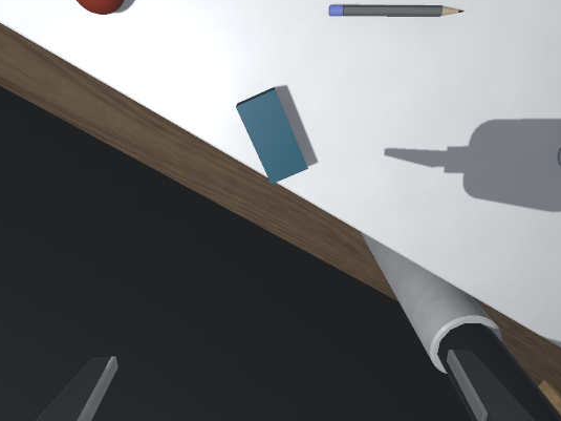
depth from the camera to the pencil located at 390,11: 0.381 meters
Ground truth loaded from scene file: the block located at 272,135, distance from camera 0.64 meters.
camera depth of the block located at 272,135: 0.64 meters
